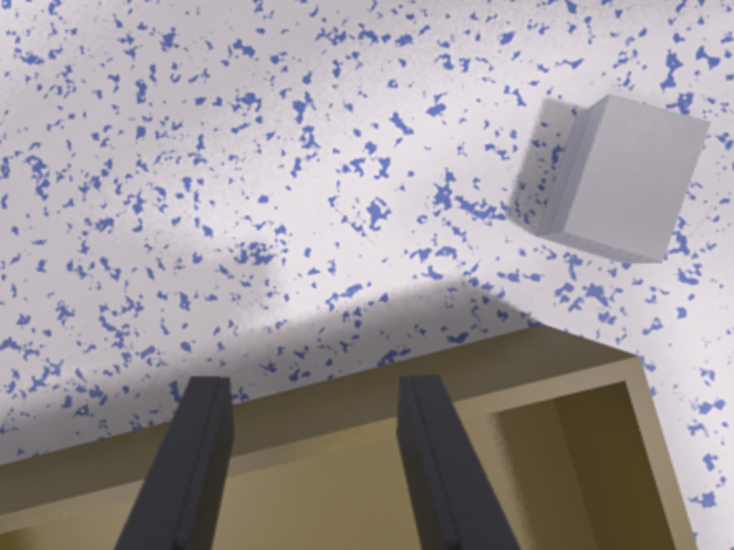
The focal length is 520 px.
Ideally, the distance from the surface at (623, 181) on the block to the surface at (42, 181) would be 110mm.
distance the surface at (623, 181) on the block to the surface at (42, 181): 212mm
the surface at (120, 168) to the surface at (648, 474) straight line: 198mm
